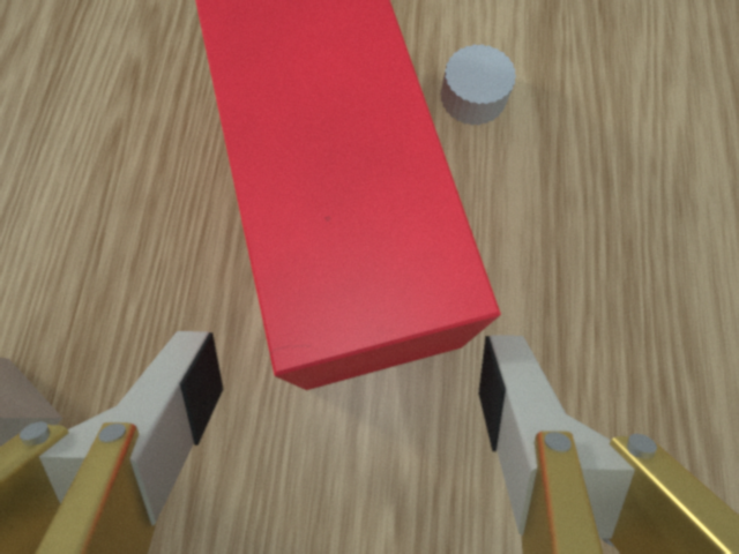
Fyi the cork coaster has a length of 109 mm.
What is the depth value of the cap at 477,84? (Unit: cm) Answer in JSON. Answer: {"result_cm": 17.7}
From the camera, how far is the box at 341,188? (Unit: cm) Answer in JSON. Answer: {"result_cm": 12}
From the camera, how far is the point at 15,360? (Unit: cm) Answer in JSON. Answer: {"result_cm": 16.3}
